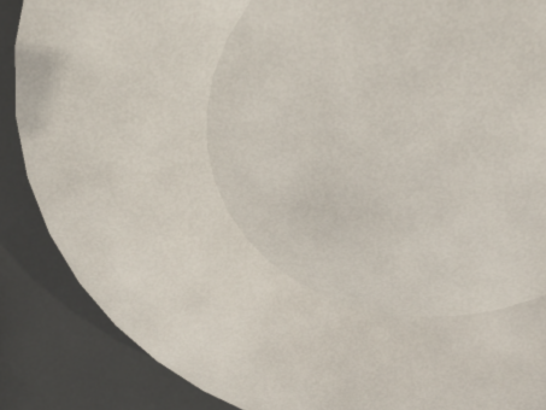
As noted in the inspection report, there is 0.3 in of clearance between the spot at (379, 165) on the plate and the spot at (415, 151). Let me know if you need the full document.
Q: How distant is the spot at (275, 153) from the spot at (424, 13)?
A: 1.5 in
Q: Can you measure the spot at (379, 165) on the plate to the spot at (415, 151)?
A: 0.3 in
